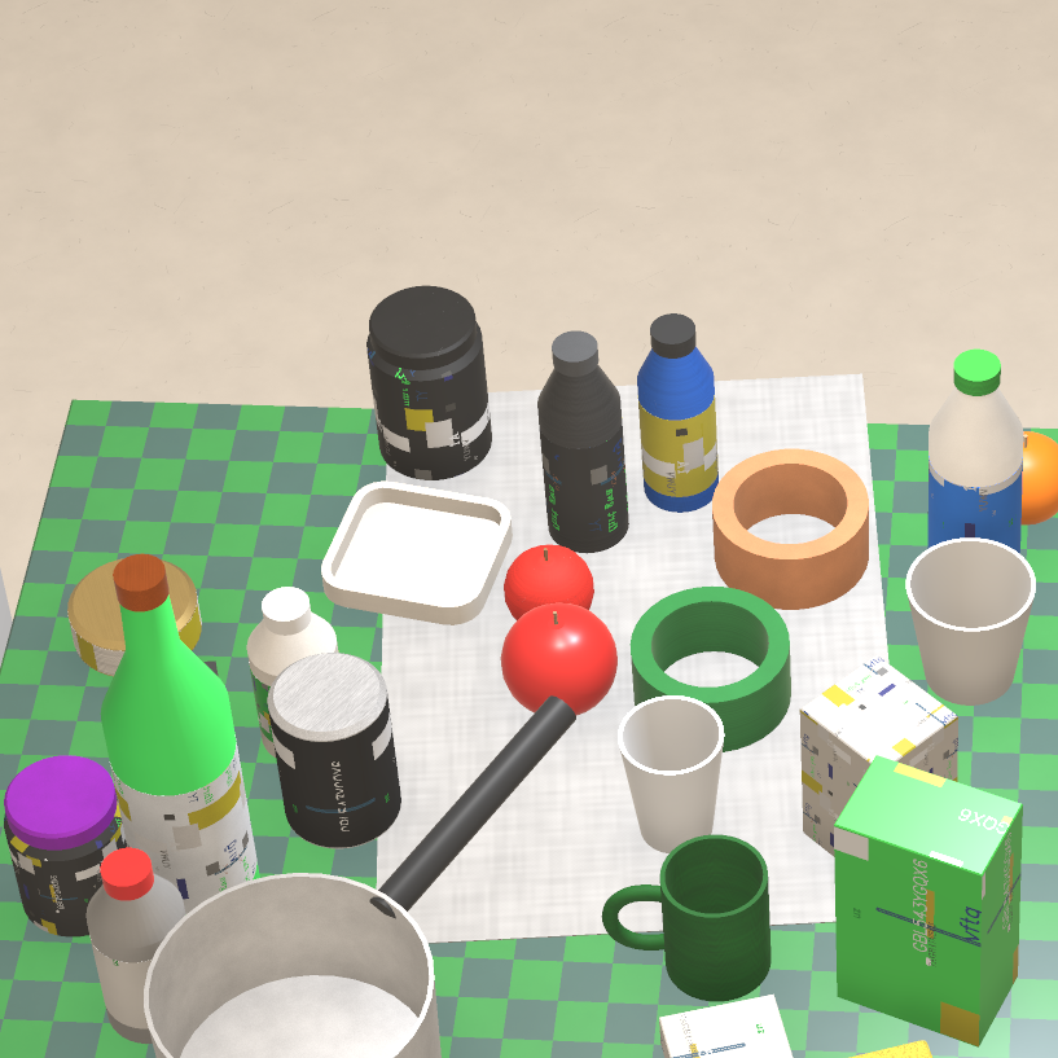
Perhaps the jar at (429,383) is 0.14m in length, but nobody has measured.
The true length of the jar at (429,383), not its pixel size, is 0.13m.
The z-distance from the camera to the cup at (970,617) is 2.73m.
